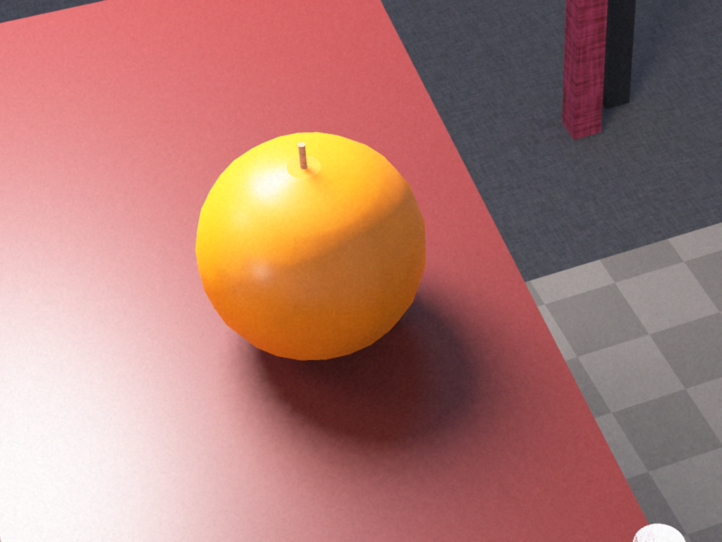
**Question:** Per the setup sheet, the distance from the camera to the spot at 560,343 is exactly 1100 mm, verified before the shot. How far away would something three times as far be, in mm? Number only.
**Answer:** 3300

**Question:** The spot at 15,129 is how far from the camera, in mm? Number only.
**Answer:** 777

